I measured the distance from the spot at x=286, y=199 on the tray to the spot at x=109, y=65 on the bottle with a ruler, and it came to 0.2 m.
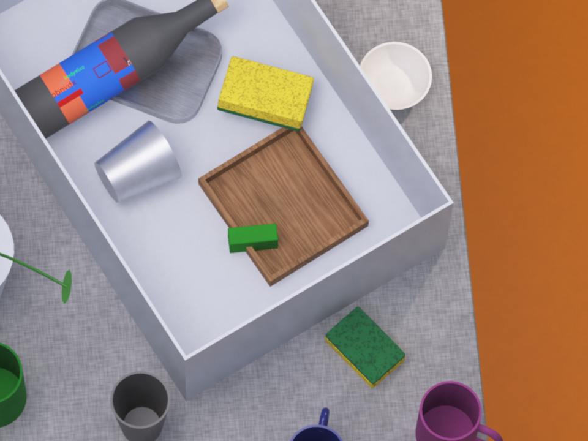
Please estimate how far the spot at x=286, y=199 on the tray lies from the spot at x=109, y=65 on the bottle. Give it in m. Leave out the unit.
0.2
